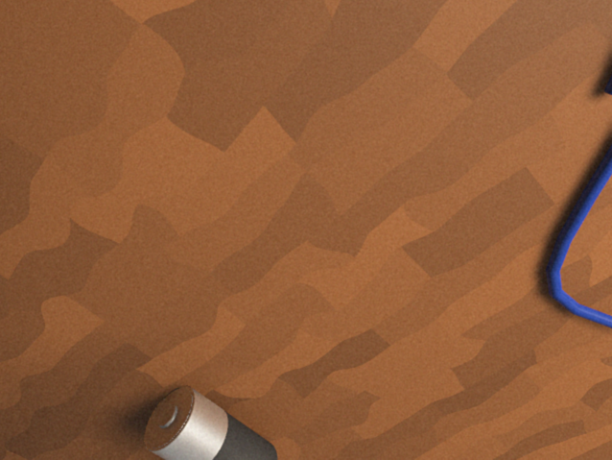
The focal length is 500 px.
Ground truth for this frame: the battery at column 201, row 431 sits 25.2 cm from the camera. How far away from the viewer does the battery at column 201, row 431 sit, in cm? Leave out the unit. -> 25.2
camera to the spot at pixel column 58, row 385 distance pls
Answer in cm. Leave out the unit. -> 26.9
